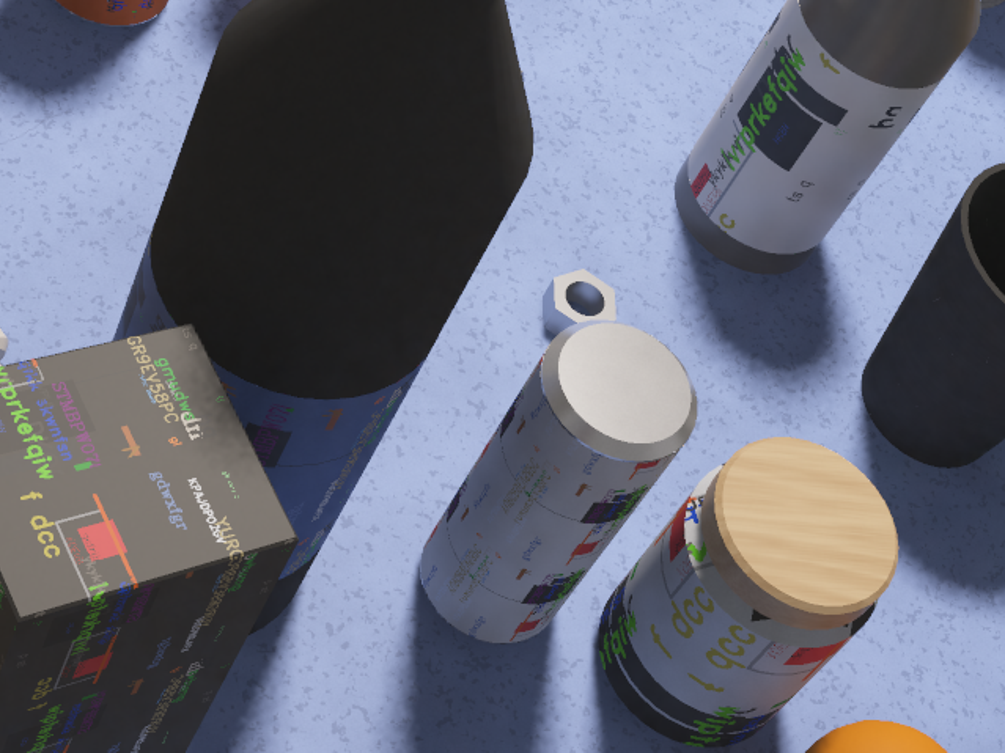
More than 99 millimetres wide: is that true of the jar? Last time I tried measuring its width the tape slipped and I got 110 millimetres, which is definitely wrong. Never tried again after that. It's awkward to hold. no
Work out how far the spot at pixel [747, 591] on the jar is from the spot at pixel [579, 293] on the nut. 204 millimetres
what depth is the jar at 714 millimetres
